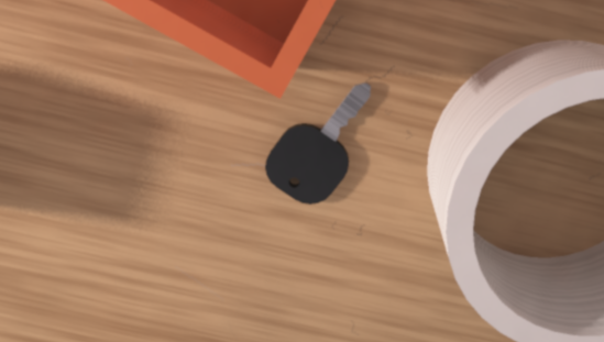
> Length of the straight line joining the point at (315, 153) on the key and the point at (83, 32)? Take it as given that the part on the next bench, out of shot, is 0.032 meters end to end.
0.09 meters
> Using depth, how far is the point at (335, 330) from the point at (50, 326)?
0.115 meters
